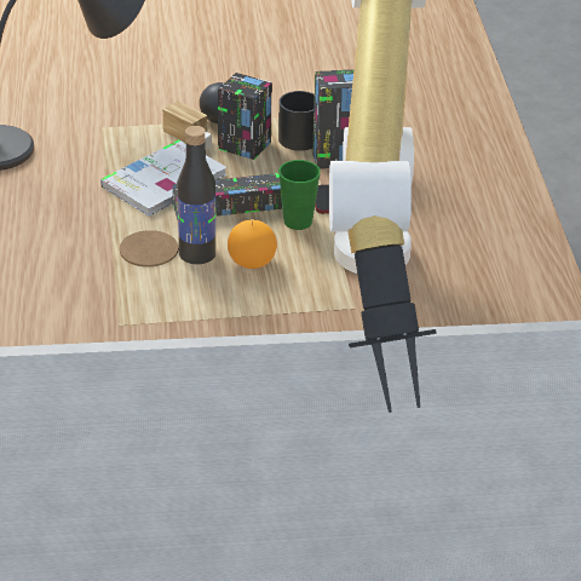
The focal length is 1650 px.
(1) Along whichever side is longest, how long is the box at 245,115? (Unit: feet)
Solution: About 0.5 ft, I think.
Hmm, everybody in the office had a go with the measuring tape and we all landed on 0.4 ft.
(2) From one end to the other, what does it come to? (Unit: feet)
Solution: 0.4 ft, going by the figure you gave.
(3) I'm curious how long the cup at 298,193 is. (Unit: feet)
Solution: It's 0.3 ft long.
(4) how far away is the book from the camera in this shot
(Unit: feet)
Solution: The camera is 8 ft from the book.
